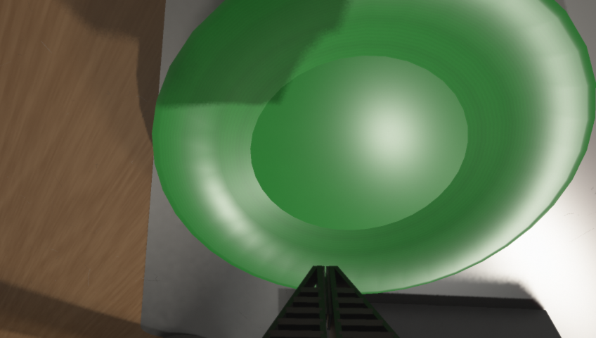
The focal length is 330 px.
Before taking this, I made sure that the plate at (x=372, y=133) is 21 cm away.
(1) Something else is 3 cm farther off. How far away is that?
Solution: 24 cm
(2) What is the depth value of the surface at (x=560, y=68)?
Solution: 15.9 cm
